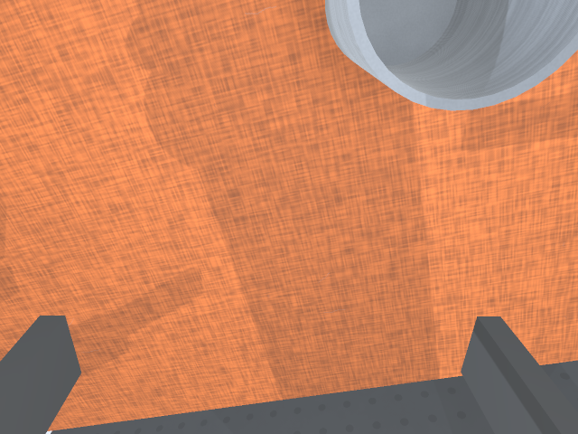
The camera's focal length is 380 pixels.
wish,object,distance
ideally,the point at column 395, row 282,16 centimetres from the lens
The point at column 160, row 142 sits 22 centimetres from the camera.
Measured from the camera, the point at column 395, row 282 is 26 centimetres away.
